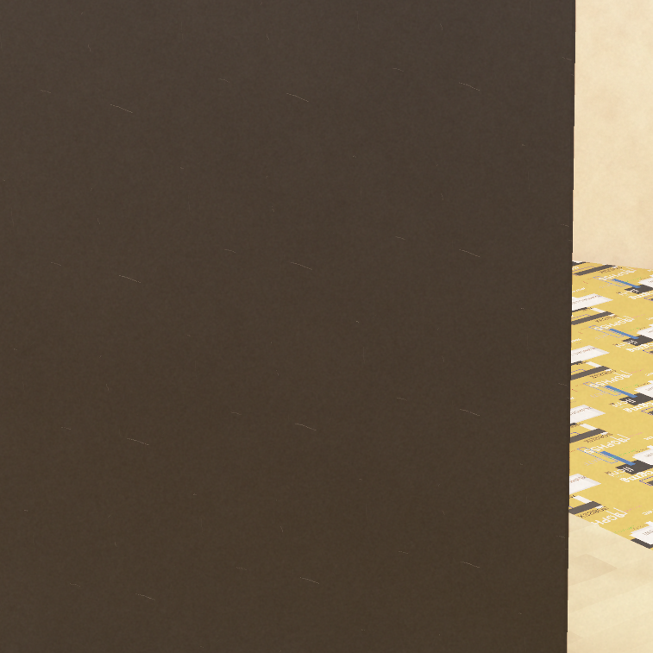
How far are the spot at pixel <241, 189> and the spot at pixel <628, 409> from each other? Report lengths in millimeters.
around 2513 mm
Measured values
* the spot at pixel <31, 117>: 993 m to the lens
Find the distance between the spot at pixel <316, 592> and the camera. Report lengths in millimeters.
around 1091 mm
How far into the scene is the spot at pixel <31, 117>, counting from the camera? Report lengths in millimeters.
It looks closer to 993 mm, so I'd double-check that 993 m.
